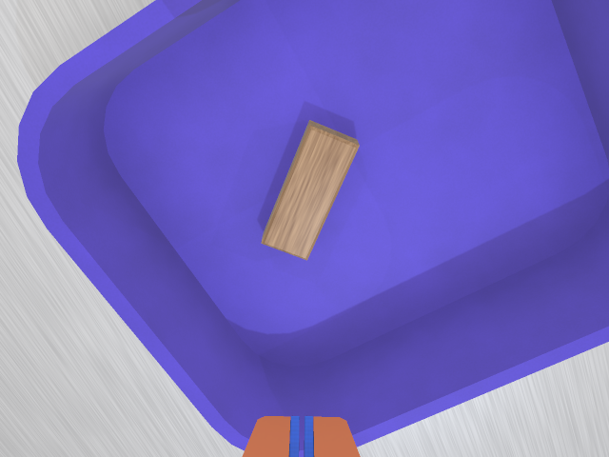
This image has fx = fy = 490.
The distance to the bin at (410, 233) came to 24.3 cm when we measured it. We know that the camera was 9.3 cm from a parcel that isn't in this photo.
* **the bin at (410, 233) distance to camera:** 24.3 cm
